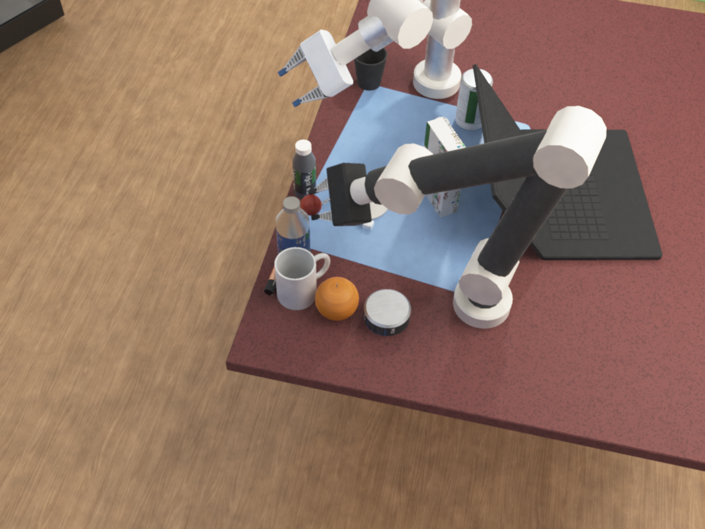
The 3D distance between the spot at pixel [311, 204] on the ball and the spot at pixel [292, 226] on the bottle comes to 7 cm.
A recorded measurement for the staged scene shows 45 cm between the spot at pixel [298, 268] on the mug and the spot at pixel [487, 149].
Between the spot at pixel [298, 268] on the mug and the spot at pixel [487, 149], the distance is 45 cm.
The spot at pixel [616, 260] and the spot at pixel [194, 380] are 104 cm apart.
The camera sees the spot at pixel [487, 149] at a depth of 126 cm.
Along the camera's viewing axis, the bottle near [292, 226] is 151 cm out.
